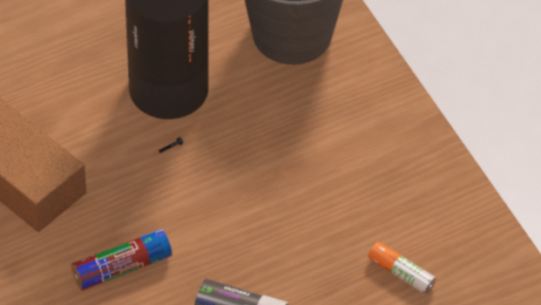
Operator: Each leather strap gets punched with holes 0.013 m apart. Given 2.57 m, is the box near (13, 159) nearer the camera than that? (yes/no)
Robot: Yes
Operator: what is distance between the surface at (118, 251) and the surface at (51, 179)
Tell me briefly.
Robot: Close to 0.07 m.
